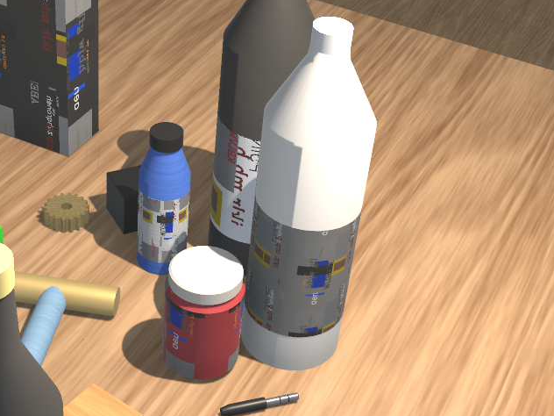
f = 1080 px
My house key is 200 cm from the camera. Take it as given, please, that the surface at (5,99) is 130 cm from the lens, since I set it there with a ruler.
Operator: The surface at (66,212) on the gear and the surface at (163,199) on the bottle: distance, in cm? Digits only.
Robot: 15.5
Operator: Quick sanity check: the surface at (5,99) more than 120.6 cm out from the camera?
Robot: yep
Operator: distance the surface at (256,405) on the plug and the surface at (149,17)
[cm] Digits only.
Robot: 79.2
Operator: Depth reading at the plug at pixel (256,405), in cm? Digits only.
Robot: 100.2
